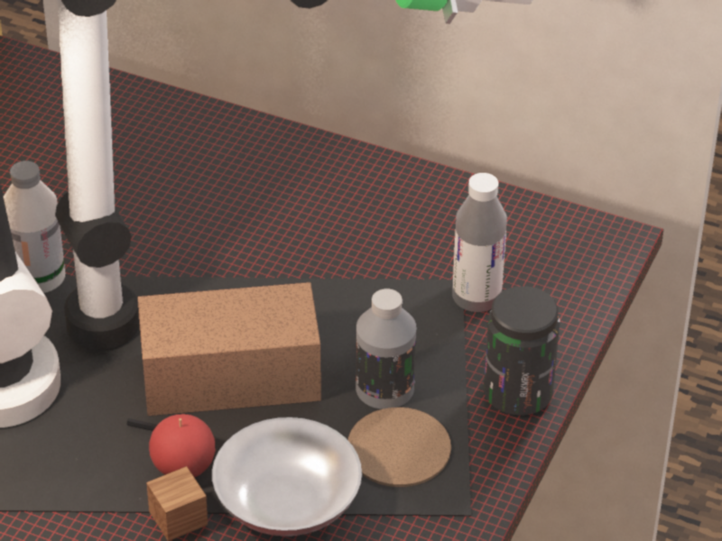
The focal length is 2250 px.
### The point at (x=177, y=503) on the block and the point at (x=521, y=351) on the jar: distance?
1.2 ft

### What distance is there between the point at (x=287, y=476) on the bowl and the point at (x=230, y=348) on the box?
0.5 ft

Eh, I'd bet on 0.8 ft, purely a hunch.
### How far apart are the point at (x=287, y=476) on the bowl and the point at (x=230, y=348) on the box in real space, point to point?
0.5 ft

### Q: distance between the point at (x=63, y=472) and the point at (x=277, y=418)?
0.7 ft

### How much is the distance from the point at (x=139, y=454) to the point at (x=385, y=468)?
0.8 ft

